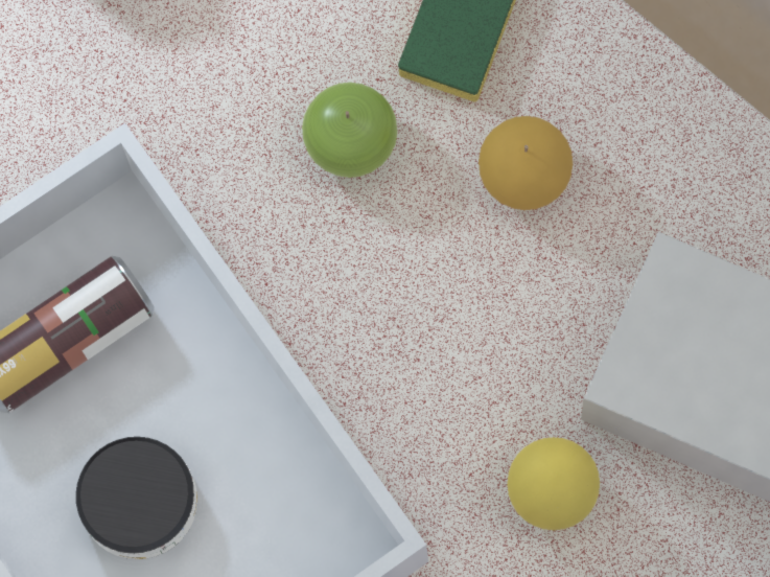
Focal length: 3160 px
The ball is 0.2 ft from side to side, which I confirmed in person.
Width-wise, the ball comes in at 0.2 ft.
